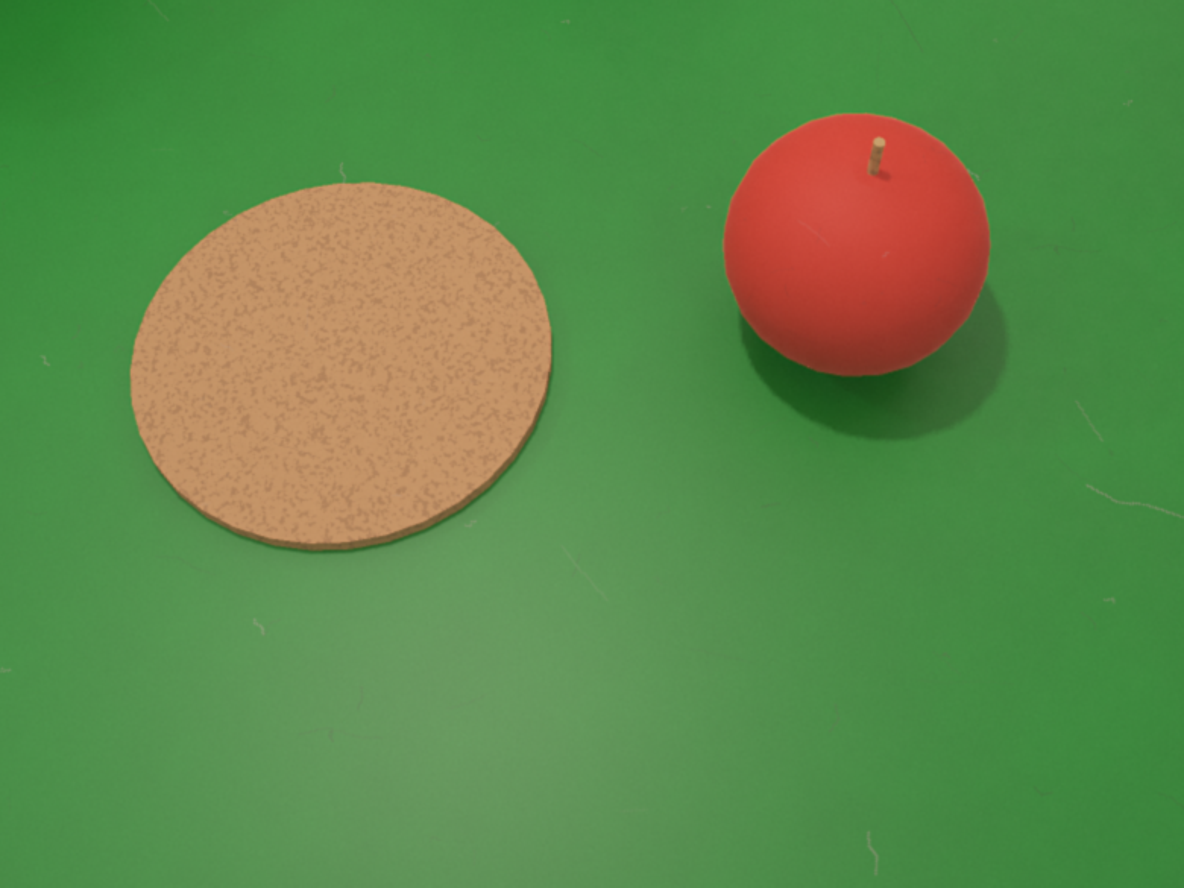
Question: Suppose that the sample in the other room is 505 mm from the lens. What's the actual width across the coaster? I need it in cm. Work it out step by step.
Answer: Distance from the camera ≈ 36.2 cm
Endpoints: (132, 366), (550, 366)
Size in pixels = 550 - 132 = 418 px
Focal length ≈ 1490 px
Actual size = distance from the camera × size in pixels / focal length = 36.2 × 418 / 1490 = 10.2 cm
